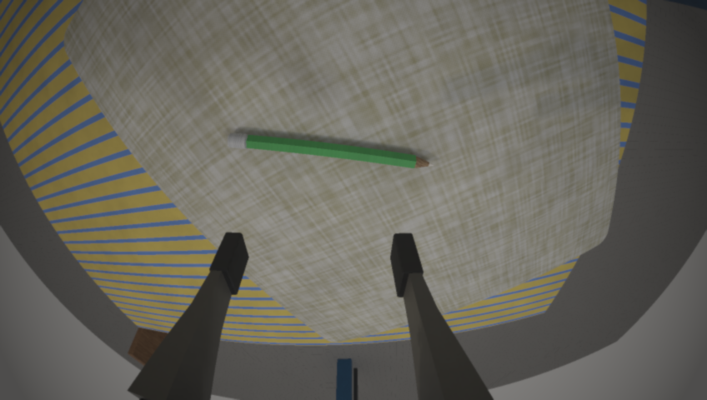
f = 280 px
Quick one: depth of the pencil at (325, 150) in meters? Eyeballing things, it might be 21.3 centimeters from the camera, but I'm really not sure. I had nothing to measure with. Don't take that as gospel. 0.182 m
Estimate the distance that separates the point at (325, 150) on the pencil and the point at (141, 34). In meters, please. 0.164 m
